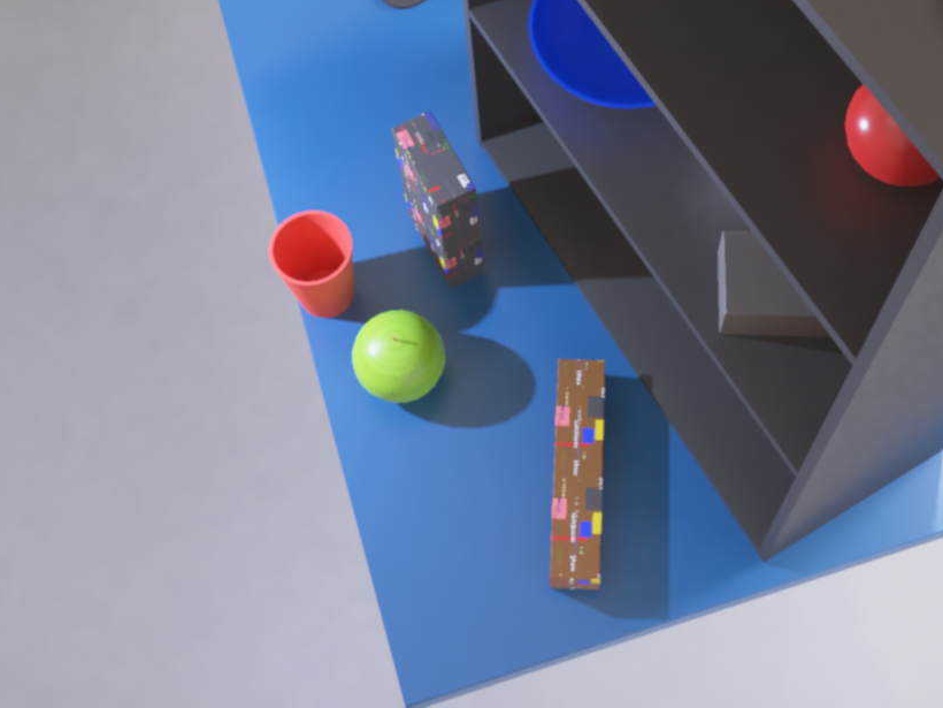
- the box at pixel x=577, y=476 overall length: 0.21m
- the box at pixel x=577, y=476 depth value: 1.23m
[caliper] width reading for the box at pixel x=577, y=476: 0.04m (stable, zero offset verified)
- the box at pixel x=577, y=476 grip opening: 0.04m
